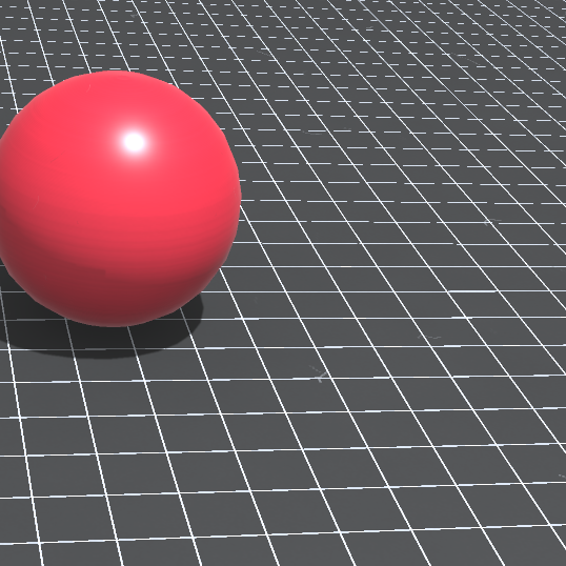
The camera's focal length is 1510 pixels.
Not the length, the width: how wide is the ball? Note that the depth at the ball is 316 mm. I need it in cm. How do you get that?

Distance from the camera ~ 31.6 cm, as given
Opposite edges: (0, 255), (227, 142)
Size in pixels = sqrt((227 - 0)**2 + (255 - 142)**2) = 254 px
Actual size = distance from the camera * size in pixels / focal length = 31.6 * 254 / 1510 = 5.3 cm
